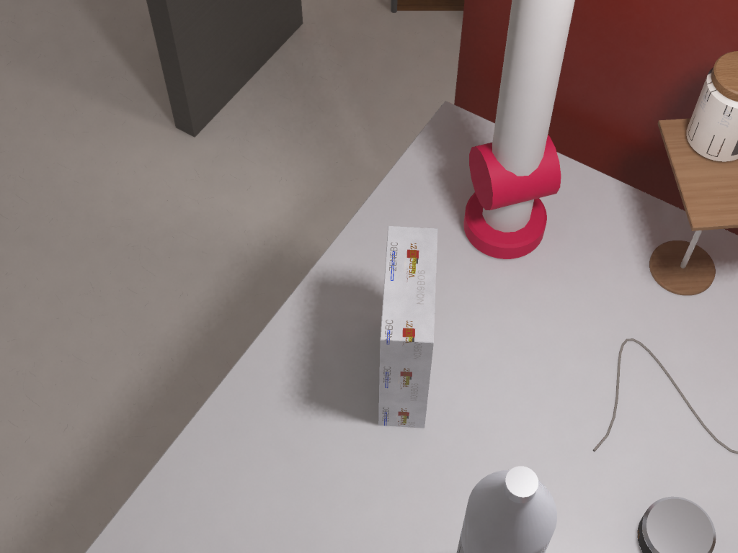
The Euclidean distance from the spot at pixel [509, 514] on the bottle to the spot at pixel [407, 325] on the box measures 25.9 cm.
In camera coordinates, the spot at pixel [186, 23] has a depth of 218.1 cm.
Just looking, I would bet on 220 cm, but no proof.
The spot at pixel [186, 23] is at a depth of 218.1 cm.
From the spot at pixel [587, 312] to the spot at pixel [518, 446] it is 22.5 cm.
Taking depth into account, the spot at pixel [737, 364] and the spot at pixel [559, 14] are 54.7 cm apart.
